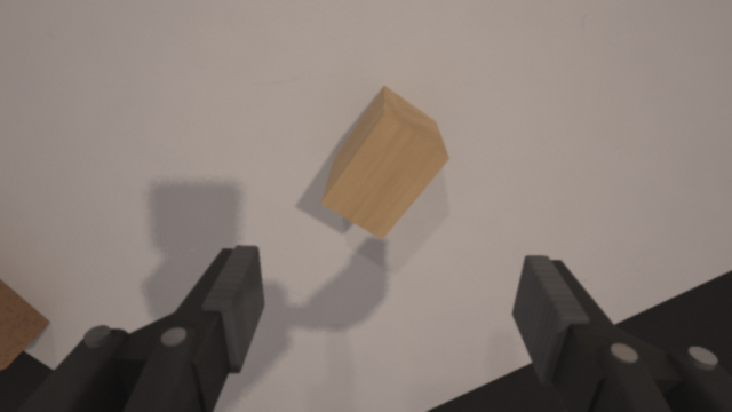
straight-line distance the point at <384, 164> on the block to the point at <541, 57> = 93 mm
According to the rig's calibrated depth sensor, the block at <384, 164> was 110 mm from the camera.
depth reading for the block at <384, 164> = 110 mm
